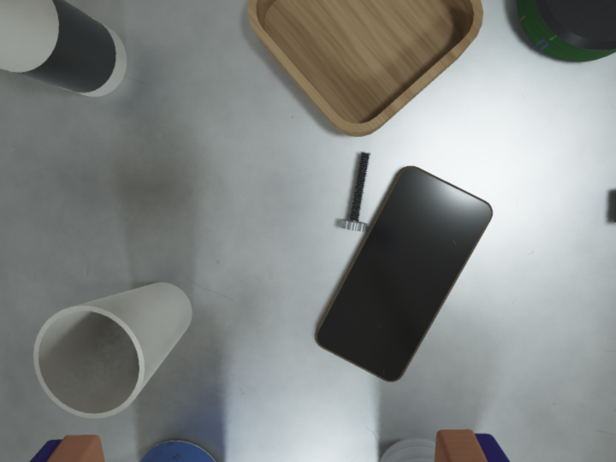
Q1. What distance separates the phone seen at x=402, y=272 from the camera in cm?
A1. The camera is 31.5 cm from the phone seen at x=402, y=272.

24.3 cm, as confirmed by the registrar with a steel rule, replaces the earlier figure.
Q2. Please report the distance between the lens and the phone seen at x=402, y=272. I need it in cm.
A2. You said it's 24.3 cm.

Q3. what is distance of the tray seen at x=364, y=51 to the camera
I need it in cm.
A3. That's 23.6 cm.

